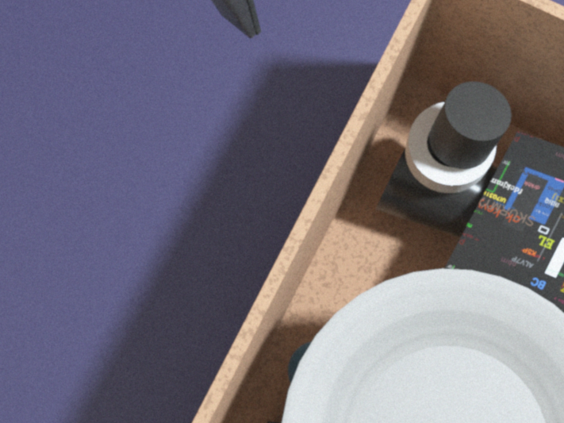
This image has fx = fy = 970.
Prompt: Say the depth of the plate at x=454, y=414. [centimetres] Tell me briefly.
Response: Roughly 54.3 centimeters.

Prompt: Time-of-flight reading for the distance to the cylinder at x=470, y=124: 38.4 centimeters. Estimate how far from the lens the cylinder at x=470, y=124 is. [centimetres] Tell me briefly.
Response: Depth: 38.4 centimeters.

